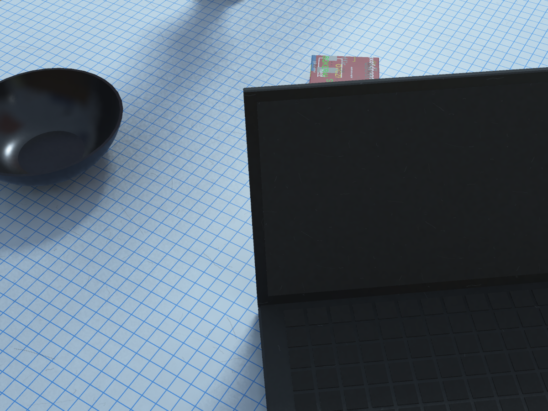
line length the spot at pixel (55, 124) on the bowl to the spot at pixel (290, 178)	33.7 centimetres
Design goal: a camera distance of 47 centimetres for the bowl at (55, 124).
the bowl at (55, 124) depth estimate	76.2 centimetres
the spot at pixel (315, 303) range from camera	59.4 centimetres
